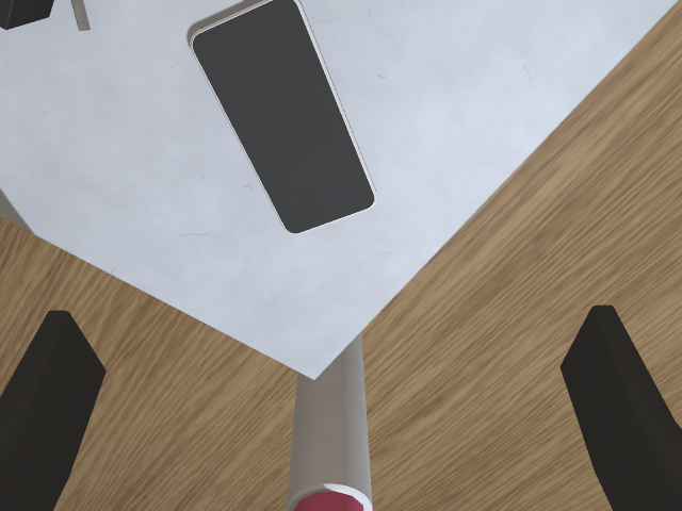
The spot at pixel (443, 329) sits 1373 millimetres from the camera.
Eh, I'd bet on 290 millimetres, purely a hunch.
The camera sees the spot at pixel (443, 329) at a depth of 1373 millimetres.
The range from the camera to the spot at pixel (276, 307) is 438 millimetres.
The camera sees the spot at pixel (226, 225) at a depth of 399 millimetres.
